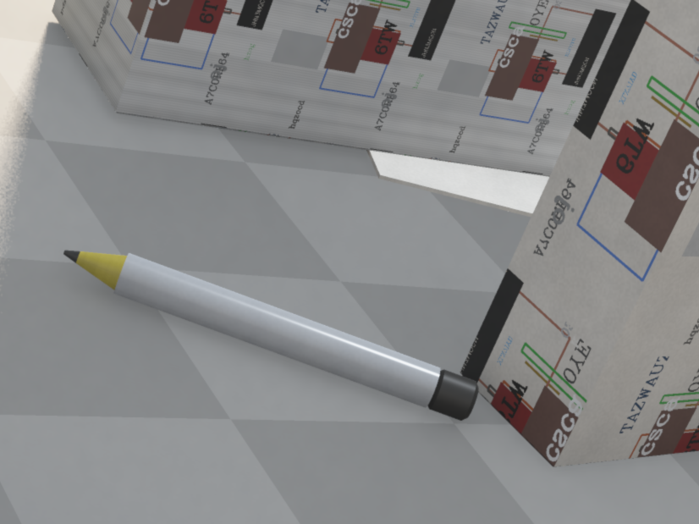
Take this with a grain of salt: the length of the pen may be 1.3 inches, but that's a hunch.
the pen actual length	3.7 inches
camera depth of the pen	16 inches
